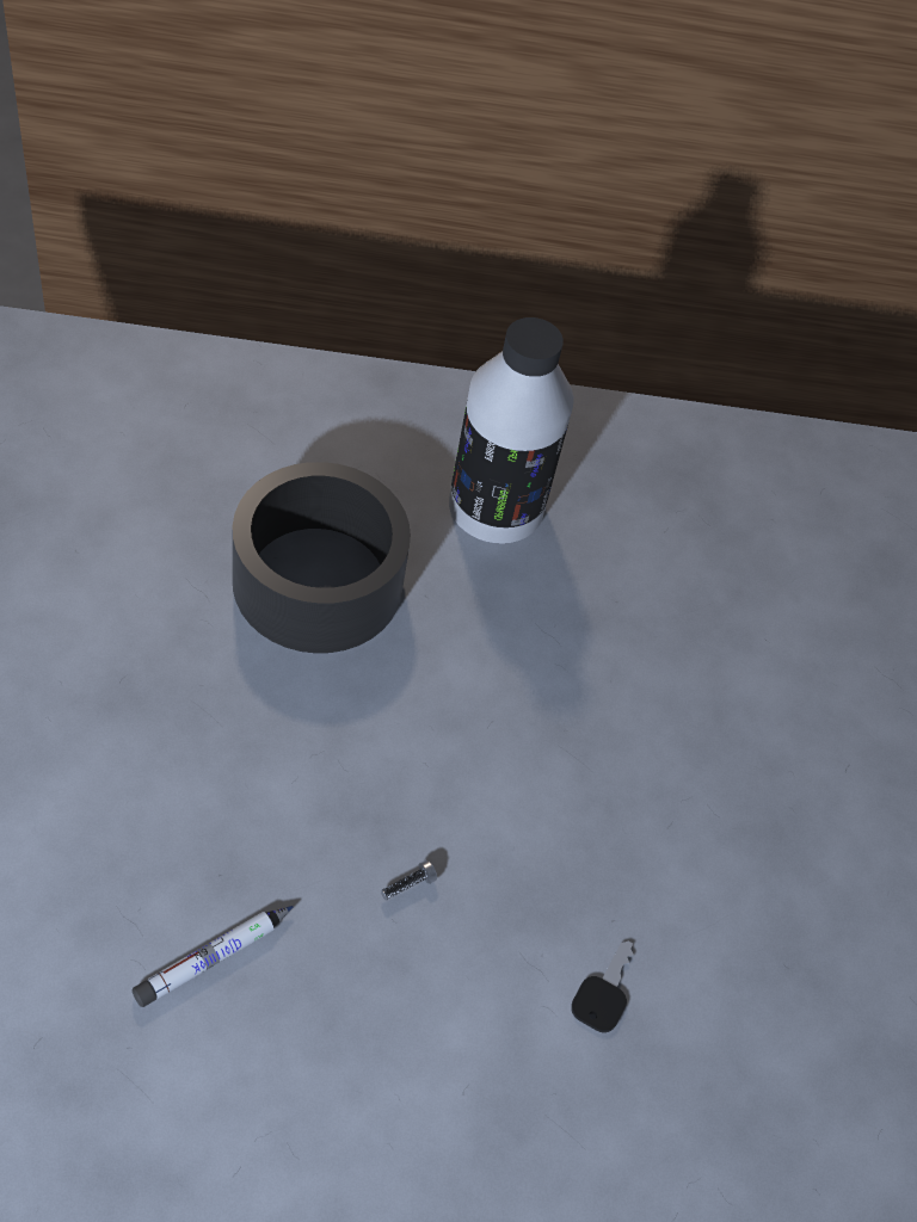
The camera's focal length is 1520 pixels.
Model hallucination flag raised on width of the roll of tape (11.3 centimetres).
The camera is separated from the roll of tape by 86.2 centimetres.
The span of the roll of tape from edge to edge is 9.2 centimetres.
